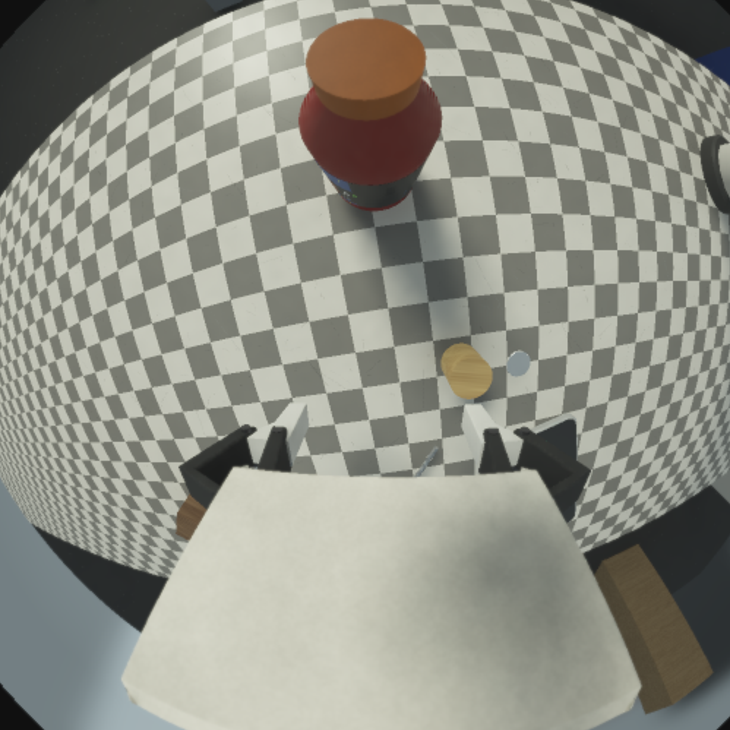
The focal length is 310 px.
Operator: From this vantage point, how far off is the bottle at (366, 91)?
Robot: 2.1 inches.
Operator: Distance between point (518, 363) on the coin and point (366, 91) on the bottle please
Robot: 7.9 inches.
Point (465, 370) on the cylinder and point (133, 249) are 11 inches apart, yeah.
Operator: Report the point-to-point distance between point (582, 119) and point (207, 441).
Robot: 16.9 inches.
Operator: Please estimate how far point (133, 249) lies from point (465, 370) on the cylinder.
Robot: 11 inches.
